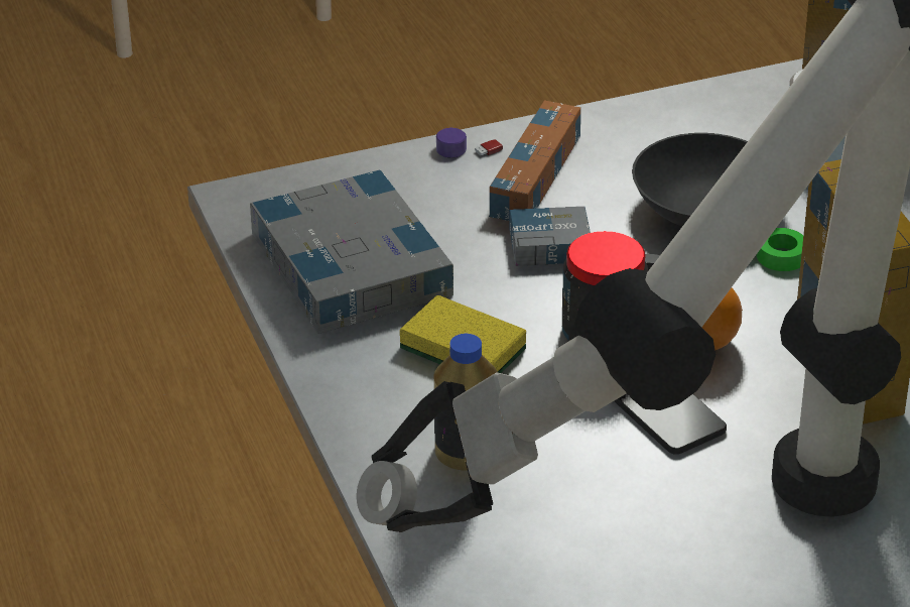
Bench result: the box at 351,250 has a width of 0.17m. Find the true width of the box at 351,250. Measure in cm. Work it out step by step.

True size ≈ 17.0 cm (from the question)
There's nothing to calculate: the width is 17.0 cm.
